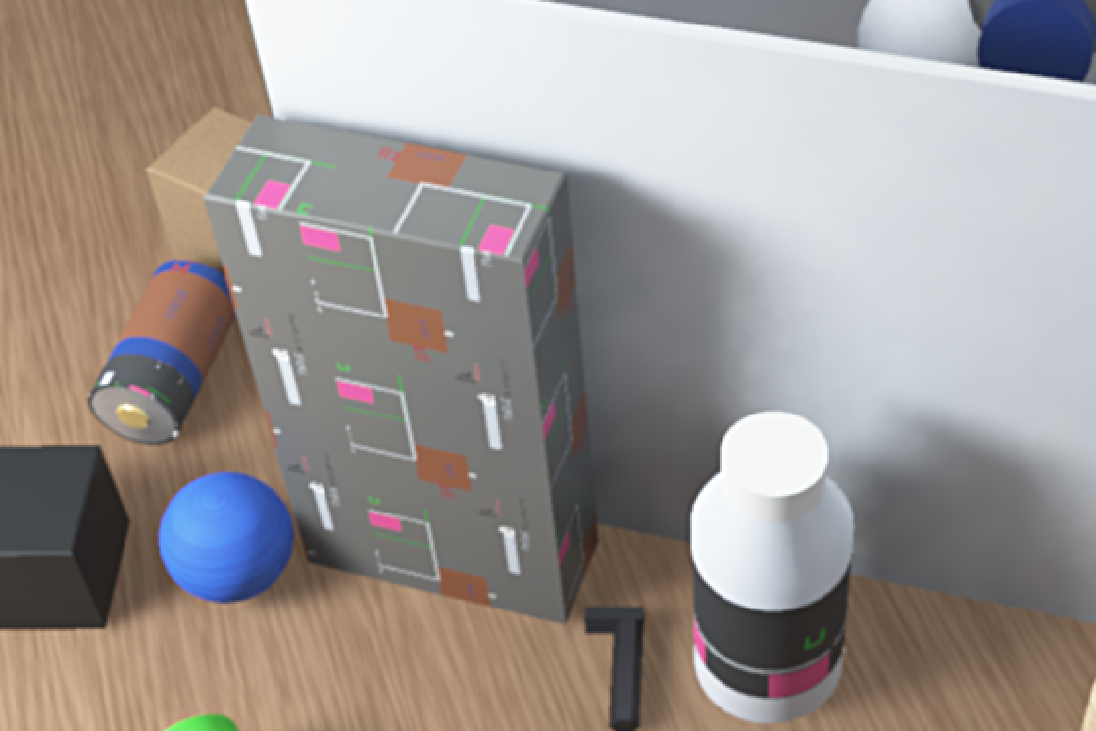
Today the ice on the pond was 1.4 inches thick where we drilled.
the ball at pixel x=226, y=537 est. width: 1.6 inches
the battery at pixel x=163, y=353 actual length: 2.7 inches
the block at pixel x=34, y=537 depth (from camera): 23.9 inches
